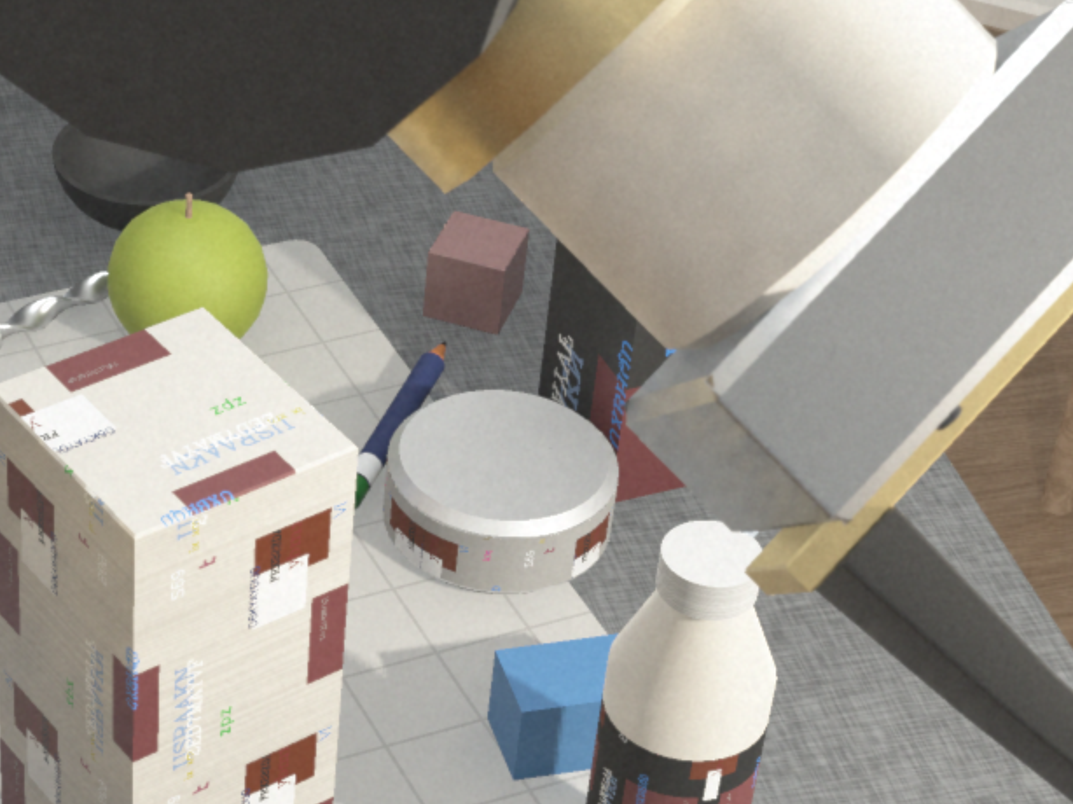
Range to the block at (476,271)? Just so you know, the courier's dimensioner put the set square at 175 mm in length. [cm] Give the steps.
True size ~ 3.9 cm
Edges: (428, 260), (522, 284)
Apparent size = sqrt((522 - 428)**2 + (284 - 260)**2) = 97 px
Focal length ~ 2920 px
Distance = focal length * true size / apparent size = 2920 * 3.9 / 97 = 117.4 cm
